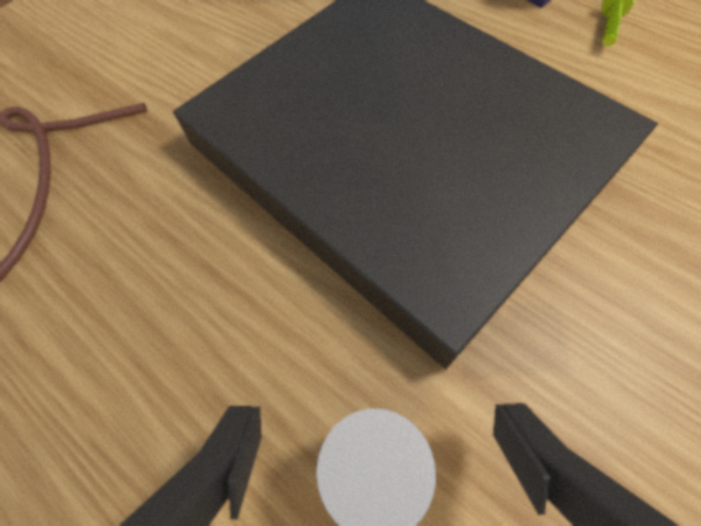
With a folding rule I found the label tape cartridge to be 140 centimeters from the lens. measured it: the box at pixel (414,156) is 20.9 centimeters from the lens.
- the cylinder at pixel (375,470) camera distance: 13.3 centimeters
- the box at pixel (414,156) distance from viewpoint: 20.9 centimeters
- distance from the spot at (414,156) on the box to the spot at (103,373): 18.1 centimeters
